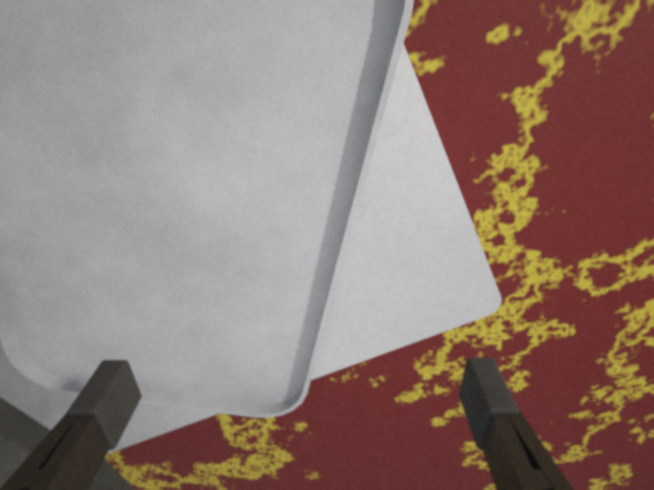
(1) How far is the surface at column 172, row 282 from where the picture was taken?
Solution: 239 mm
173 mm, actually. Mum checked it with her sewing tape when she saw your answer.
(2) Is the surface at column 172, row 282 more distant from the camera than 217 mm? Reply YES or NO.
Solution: NO
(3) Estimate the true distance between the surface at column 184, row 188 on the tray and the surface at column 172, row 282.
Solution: 48 mm
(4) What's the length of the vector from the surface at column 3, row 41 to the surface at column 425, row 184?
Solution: 152 mm
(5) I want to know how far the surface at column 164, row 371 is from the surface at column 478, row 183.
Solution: 183 mm
